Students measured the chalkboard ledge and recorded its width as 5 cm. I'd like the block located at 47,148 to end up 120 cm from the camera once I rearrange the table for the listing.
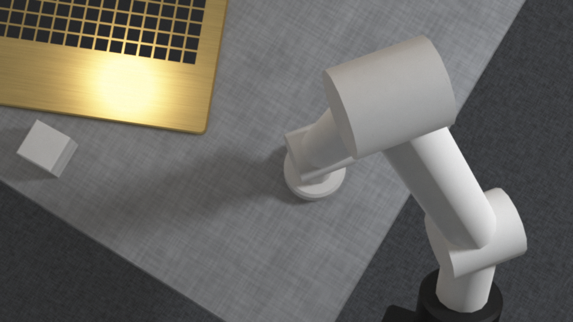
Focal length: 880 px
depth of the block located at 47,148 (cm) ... 106
